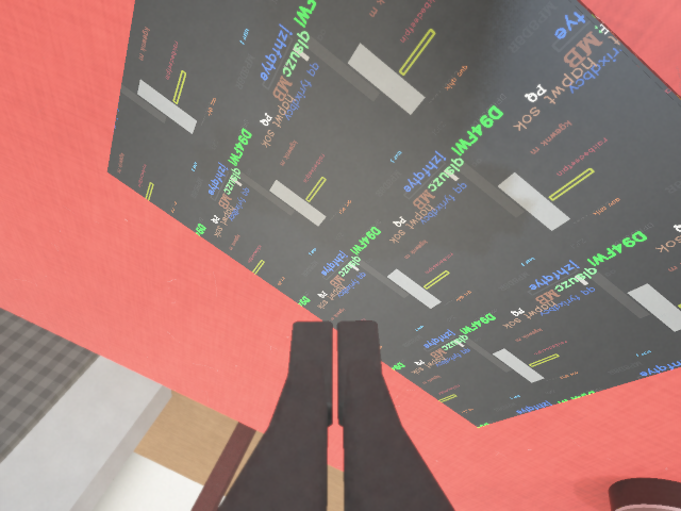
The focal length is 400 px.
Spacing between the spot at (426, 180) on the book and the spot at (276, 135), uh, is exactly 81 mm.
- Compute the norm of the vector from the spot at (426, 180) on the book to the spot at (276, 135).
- 81 mm
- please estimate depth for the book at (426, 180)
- approximately 198 mm
